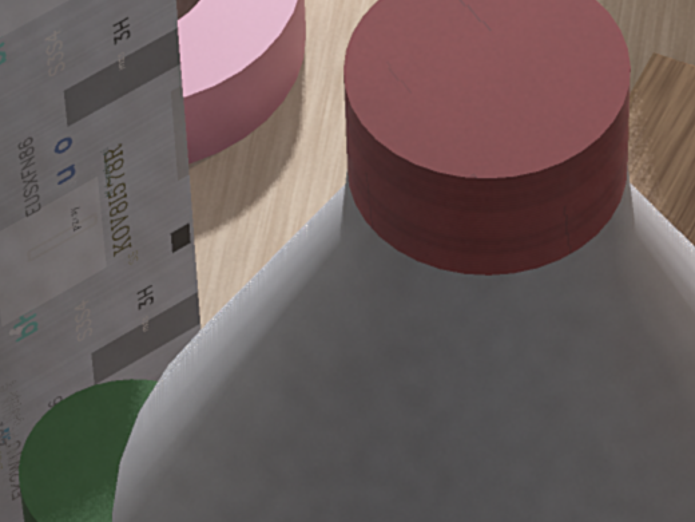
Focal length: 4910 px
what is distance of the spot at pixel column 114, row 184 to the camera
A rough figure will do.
74 centimeters
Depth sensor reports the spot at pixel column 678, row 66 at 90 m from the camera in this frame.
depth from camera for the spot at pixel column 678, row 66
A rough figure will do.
It looks closer to 90 centimeters, so I'd double-check that 90 m.
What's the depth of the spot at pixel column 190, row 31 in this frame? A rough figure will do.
91 centimeters
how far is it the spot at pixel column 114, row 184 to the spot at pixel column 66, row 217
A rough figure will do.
1 centimeter
